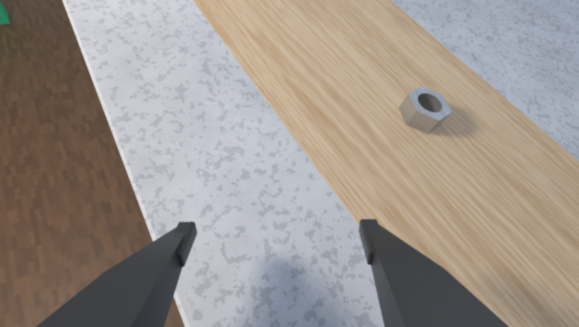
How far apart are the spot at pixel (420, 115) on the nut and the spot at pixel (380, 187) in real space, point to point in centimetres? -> 7.2cm.
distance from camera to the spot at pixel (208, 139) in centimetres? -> 20.9cm.
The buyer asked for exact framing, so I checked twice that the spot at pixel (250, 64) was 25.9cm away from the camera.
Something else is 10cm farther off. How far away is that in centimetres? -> 35.9cm.
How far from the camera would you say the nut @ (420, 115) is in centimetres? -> 24.3cm.
